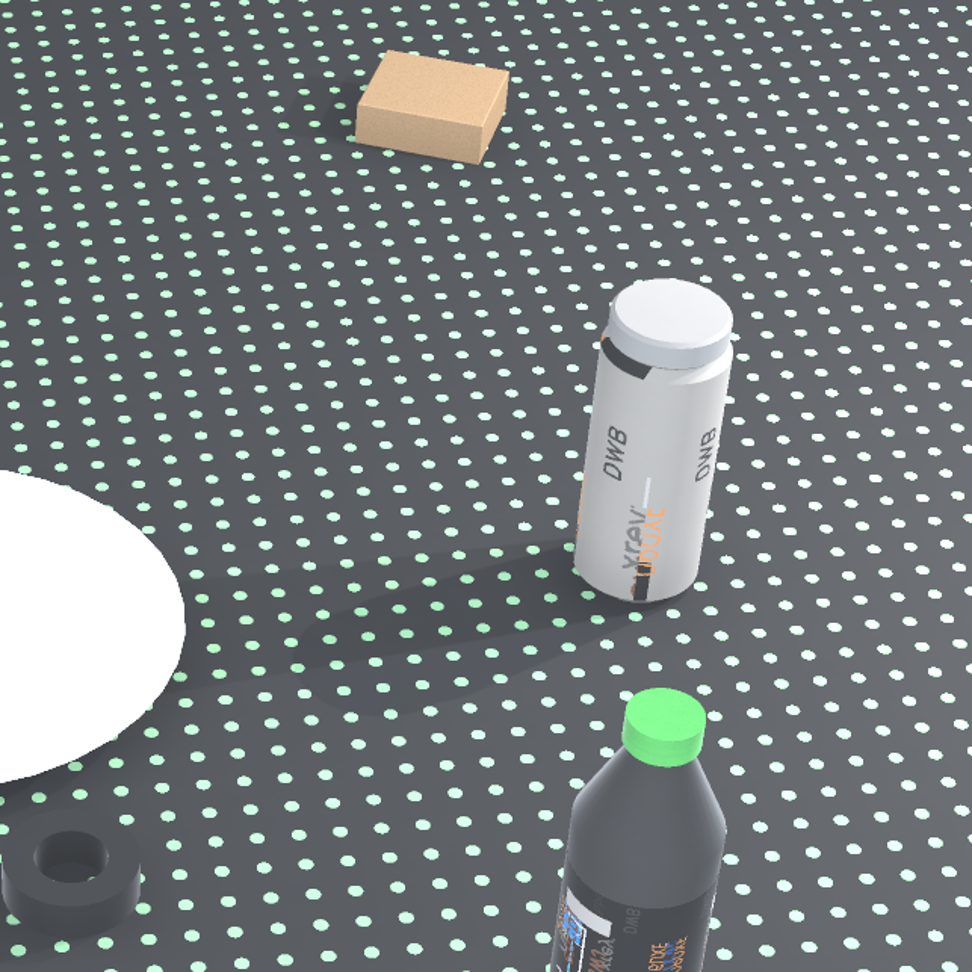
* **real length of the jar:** 16cm
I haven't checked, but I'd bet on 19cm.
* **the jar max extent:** 16cm
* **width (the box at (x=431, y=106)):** 8cm
